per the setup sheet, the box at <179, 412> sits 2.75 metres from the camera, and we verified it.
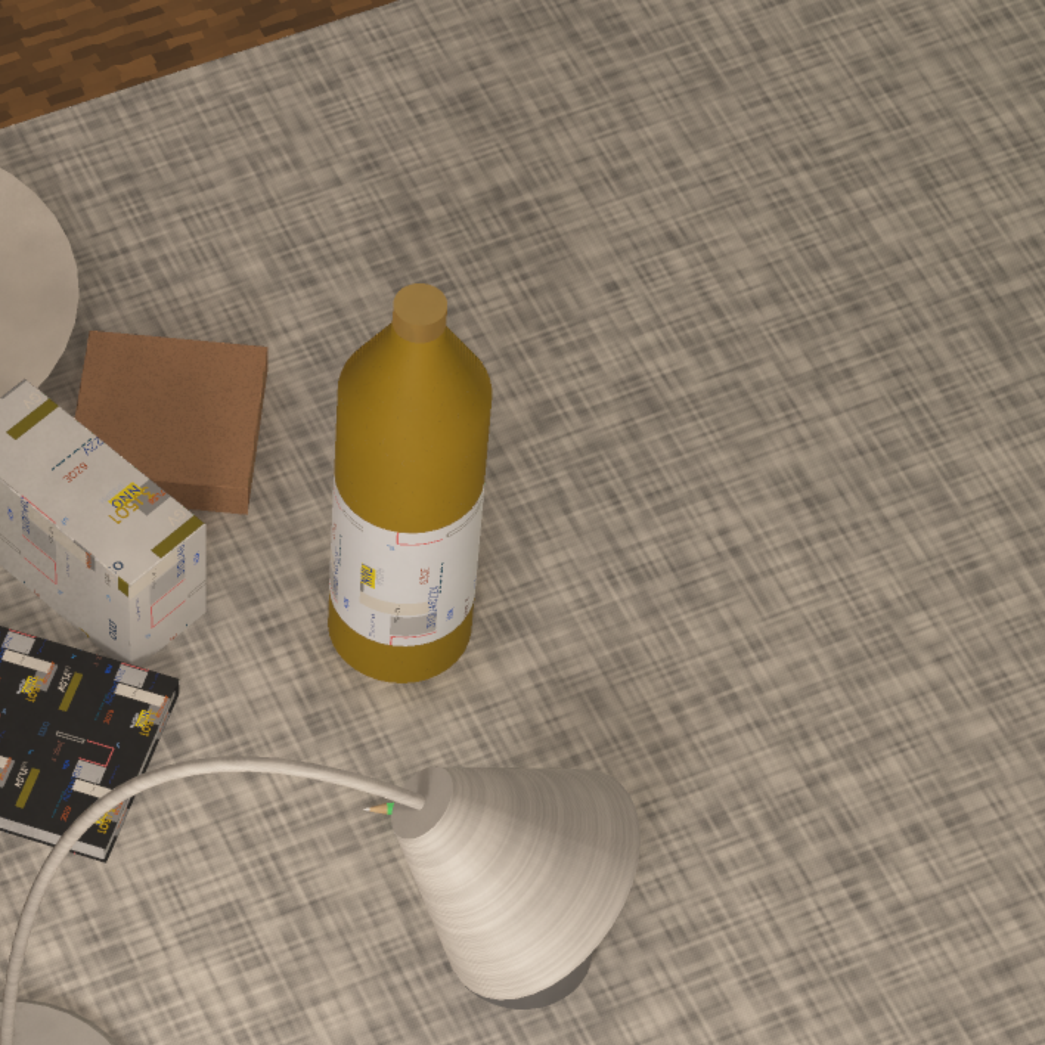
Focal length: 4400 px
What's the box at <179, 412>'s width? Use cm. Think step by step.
Depth = 275.0 cm, as given
Edges: (78, 407), (259, 432)
Size in pixels = sqrt((259 - 78)^2 + (432 - 407)^2) = 183 px
Physical size = depth * size in pixels / focal length = 275.0 * 183 / 4400 = 11.4 cm
